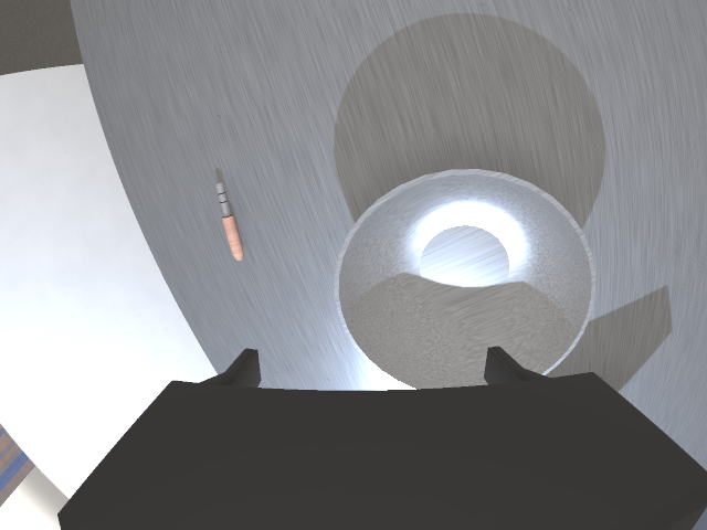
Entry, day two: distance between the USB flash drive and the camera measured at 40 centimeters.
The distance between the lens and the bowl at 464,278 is 26 centimeters.
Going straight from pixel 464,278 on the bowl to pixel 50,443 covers 54 centimeters.
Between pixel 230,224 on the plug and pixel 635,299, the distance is 35 centimeters.
